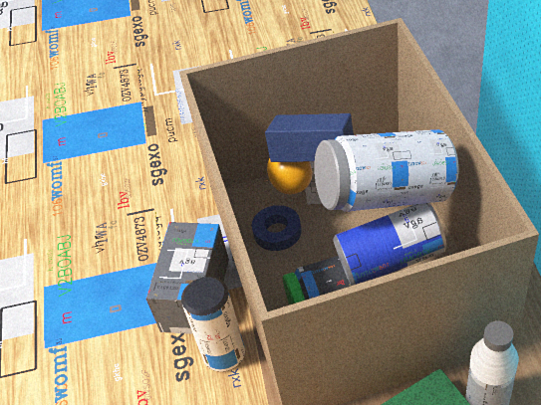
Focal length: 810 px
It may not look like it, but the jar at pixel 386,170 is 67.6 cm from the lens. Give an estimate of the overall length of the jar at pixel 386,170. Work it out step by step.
Distance = 67.6 cm (as stated)
Endpoints: (314, 175), (458, 165)
Span in pixels = √((458 − 314)² + (175 − 165)²) = 144 px
True span = distance × span in pixels / focal length = 67.6 × 144 / 810 = 12.0 cm
